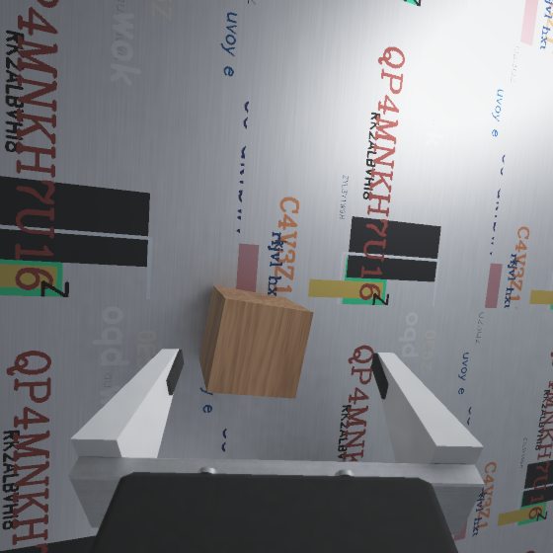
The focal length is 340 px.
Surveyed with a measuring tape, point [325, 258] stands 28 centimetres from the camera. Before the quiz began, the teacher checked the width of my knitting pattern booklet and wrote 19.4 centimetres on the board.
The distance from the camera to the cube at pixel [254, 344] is 20.9 centimetres.
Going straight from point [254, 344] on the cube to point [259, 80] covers 18.9 centimetres.
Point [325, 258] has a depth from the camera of 28 centimetres.
